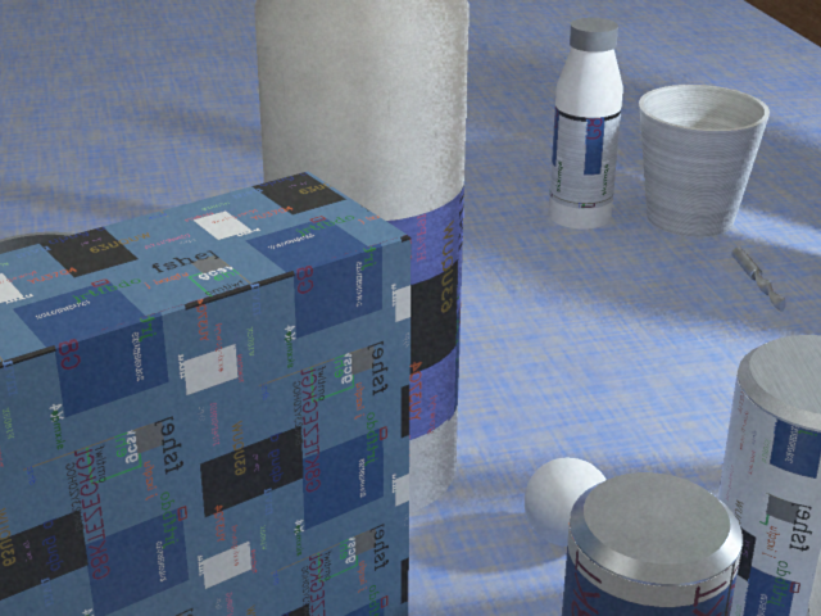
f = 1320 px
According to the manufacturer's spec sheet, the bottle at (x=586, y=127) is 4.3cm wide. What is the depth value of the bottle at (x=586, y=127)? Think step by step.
Physical span = 4.3 cm (given)
Edges: (555, 120), (619, 125)
Apparent span = √((619 − 555)² + (125 − 120)²) = 64 px
Distance = focal length × physical span / apparent span = 1320 × 4.3 / 64 = 88.7 cm
